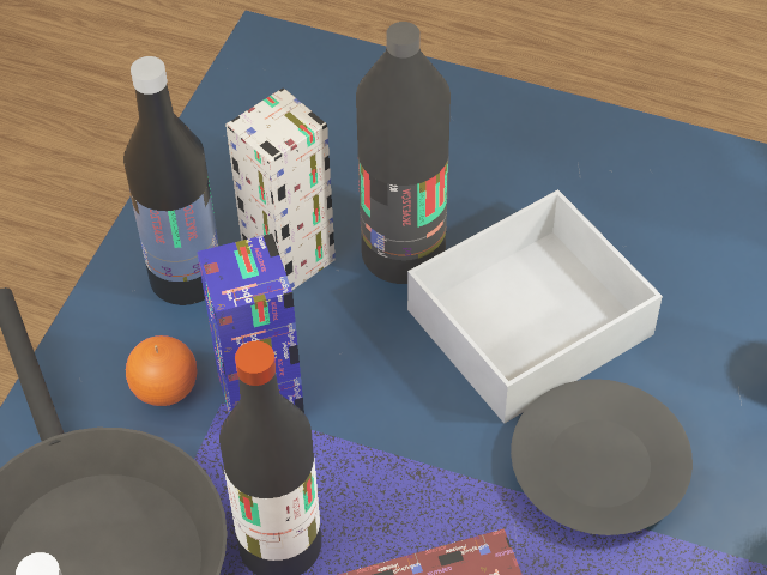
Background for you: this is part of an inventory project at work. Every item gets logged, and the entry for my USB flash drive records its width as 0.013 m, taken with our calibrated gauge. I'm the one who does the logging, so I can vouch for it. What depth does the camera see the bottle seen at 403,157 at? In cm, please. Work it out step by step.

Real span: about 8.5 cm
Opposite edges: (358, 152), (448, 152)
Apparent span = 448 - 358 = 90 px
Focal length: about 1560 px
Depth = focal length * real span / apparent span = 1560 * 8.5 / 90 = 147.3 cm
